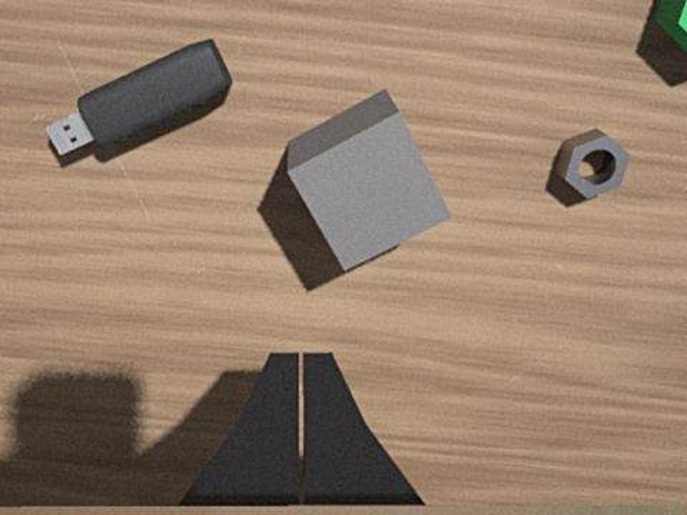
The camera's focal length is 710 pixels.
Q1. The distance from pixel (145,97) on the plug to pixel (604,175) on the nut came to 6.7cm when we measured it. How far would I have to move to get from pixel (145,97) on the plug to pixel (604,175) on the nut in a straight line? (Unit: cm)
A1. 6.7cm.

